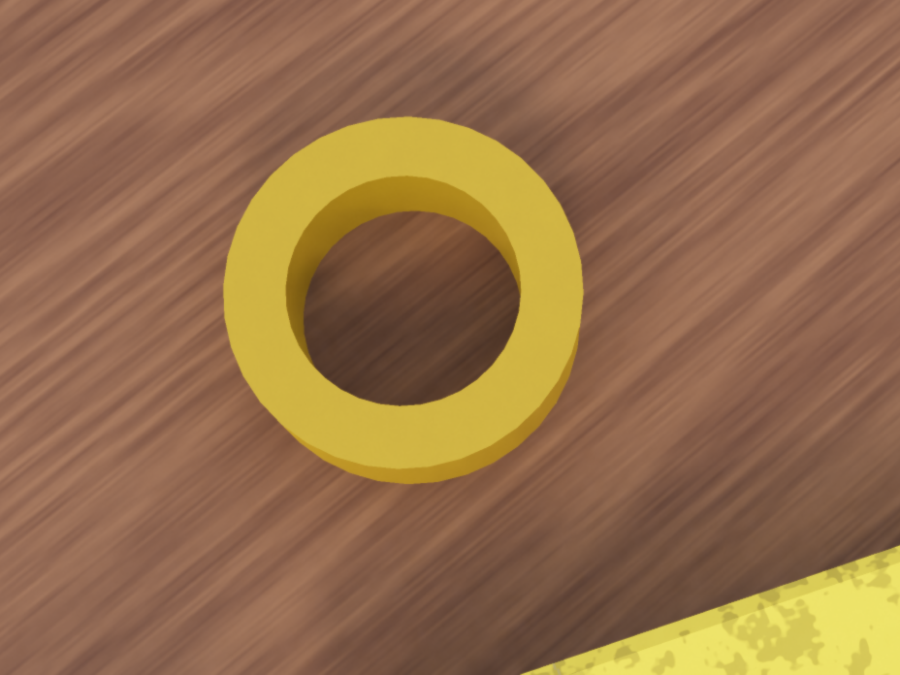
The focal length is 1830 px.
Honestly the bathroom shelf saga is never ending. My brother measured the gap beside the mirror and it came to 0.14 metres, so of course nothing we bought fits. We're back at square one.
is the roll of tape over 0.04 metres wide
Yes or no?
yes

